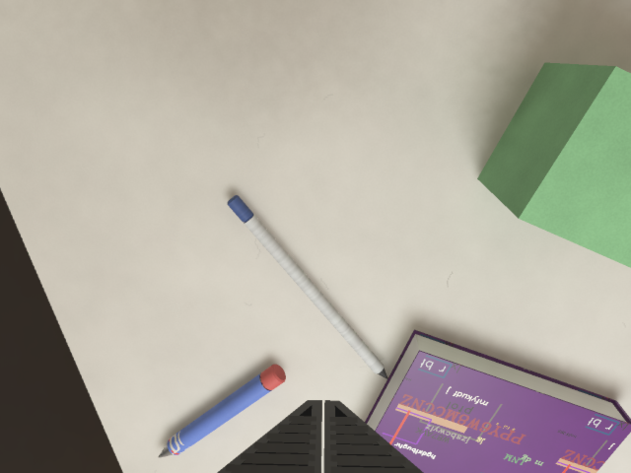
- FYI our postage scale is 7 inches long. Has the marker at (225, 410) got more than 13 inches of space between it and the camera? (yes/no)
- No
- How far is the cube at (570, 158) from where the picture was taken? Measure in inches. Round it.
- The camera is 6 inches from the cube at (570, 158).
